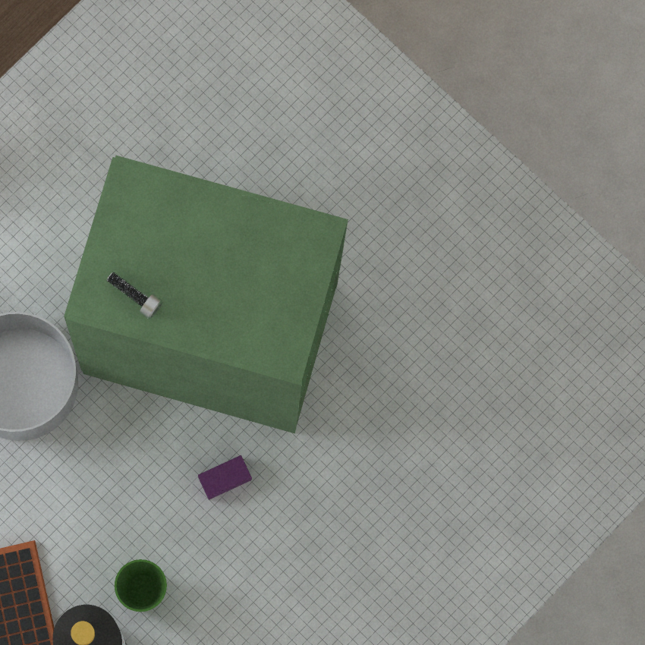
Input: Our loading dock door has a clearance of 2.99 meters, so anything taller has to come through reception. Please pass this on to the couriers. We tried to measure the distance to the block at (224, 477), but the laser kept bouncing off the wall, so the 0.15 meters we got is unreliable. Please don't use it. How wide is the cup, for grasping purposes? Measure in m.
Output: 0.07 meters
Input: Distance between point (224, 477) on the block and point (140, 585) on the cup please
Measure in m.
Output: 0.19 meters
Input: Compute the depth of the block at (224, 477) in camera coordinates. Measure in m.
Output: 3.69 meters
